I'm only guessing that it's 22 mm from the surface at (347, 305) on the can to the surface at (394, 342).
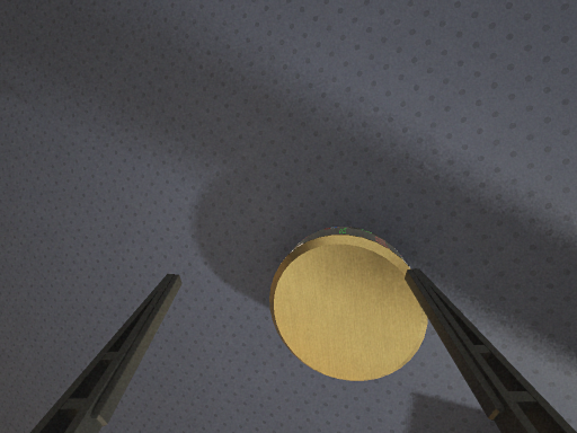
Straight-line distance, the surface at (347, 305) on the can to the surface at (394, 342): 30 mm.
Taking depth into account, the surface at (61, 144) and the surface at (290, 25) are 217 mm apart.
